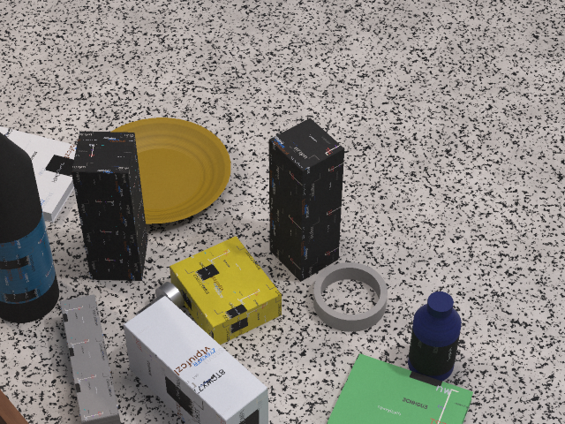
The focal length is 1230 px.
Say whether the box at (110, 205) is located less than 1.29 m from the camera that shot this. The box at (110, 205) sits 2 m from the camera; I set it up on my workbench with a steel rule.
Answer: No
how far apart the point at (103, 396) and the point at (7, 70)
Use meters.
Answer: 0.87 m
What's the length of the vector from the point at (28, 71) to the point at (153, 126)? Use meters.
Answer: Straight line: 0.33 m.
